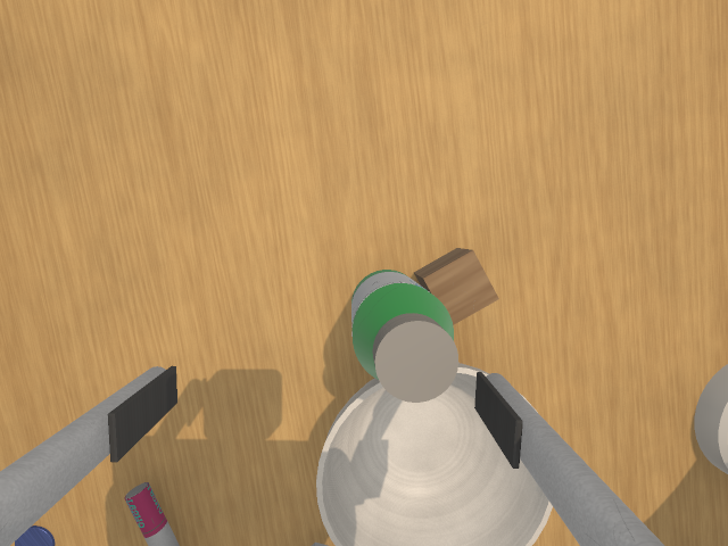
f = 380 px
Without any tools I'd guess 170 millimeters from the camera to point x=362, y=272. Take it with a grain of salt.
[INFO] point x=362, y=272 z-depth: 241 millimeters.
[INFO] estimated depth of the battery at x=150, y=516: 239 millimeters.
